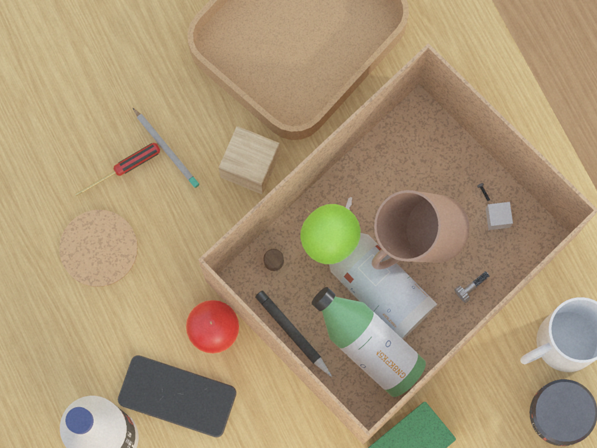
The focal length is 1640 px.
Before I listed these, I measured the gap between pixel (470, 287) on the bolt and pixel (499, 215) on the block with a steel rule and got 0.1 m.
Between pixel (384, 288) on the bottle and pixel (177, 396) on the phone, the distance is 0.3 m.
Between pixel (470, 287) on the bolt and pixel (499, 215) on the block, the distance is 0.1 m.
